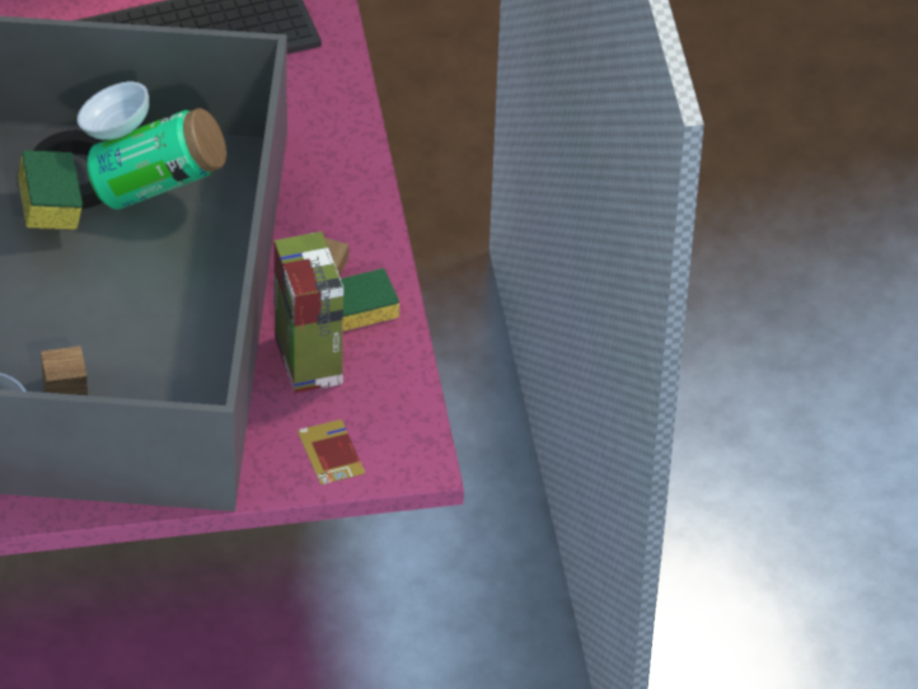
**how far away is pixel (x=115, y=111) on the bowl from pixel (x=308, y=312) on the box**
1.4 feet

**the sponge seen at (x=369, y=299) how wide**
0.2 feet

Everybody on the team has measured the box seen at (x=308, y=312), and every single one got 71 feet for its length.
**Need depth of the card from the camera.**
16.4 feet

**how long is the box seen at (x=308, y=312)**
About 0.6 feet, going by the photo. Is 71 feet a typo?

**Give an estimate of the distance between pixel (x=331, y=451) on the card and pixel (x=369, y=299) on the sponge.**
0.7 feet

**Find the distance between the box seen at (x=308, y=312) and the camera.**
16.3 feet

